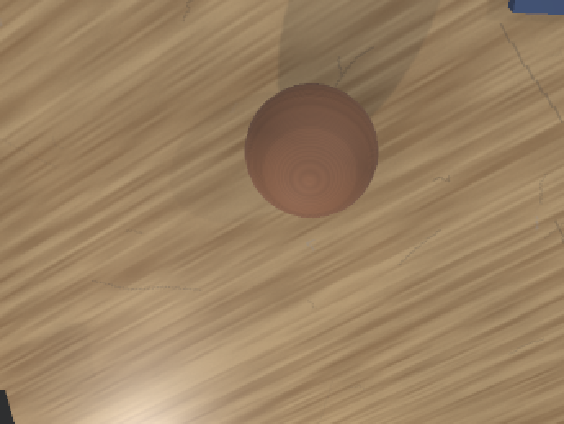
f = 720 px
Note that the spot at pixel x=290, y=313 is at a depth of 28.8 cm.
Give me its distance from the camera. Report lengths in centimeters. 28.8
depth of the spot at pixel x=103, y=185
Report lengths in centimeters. 26.7
